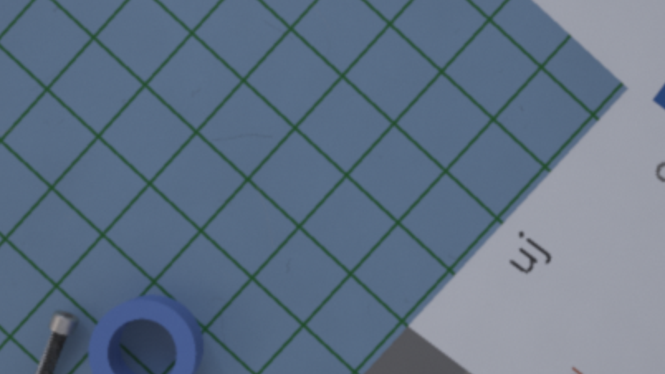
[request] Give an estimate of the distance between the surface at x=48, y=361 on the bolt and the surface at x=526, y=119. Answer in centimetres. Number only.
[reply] 25.5
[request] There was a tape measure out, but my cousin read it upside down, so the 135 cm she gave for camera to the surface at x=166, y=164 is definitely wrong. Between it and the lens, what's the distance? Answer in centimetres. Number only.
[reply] 36.7
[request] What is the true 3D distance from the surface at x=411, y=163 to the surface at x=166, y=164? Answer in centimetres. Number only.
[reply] 11.8
